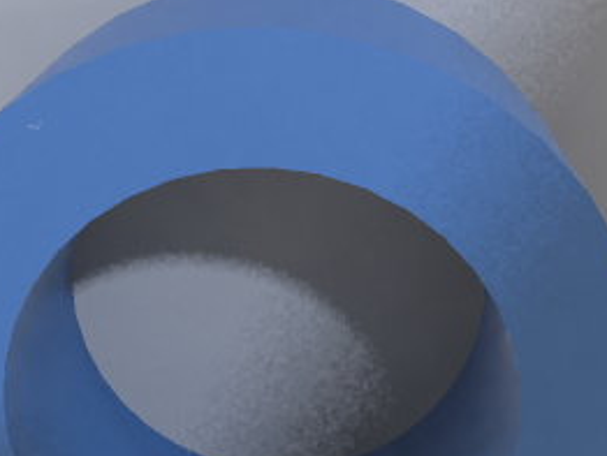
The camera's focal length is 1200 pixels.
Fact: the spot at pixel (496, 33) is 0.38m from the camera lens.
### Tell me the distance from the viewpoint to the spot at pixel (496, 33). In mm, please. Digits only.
380

